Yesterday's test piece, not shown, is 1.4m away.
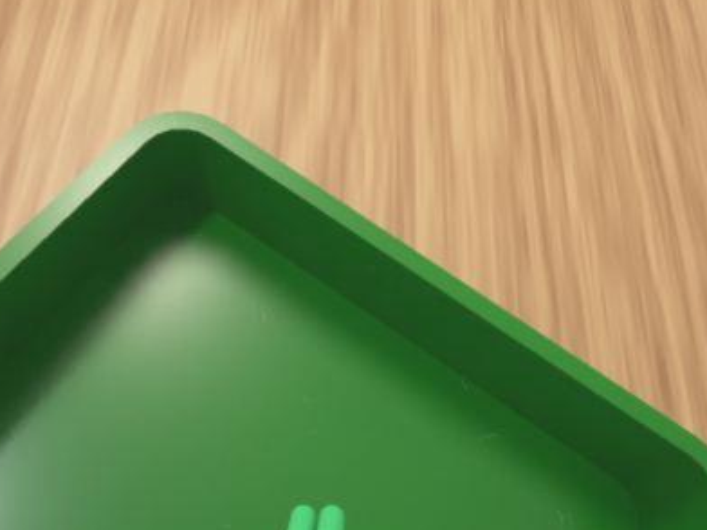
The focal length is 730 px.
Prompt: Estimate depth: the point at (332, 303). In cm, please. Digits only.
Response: 20

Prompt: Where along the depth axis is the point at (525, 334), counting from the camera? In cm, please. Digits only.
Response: 16.9

